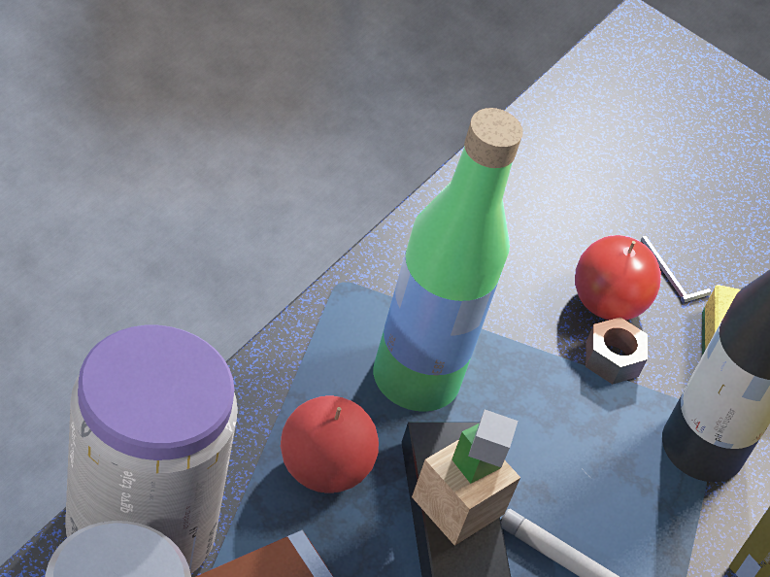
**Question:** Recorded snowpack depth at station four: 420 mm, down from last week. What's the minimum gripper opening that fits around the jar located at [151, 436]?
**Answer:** 85 mm

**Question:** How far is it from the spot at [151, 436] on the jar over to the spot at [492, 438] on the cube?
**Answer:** 198 mm

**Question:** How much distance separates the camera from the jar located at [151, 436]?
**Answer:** 855 mm

